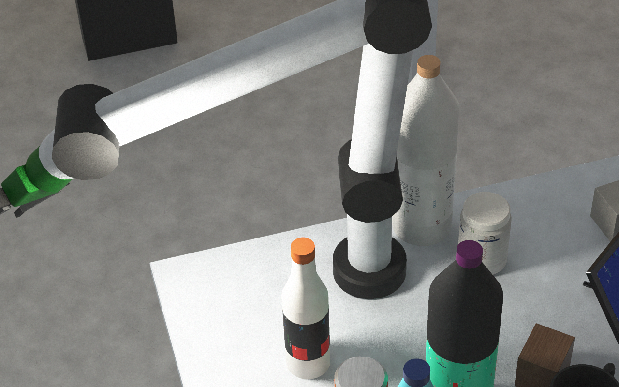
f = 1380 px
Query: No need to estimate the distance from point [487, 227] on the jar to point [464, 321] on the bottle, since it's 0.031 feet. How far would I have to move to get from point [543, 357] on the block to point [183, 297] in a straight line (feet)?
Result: 1.7 feet
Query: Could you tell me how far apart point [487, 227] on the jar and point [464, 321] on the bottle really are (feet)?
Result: It looks closer to 1 foot, so I'd double-check that 0.031 feet.
